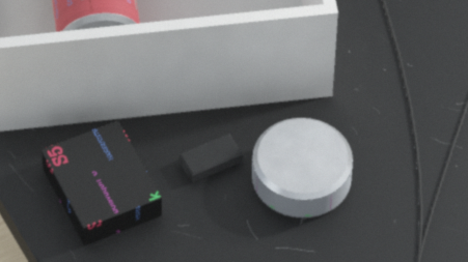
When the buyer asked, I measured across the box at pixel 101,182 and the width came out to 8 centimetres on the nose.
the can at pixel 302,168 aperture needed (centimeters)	9
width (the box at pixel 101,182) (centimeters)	8
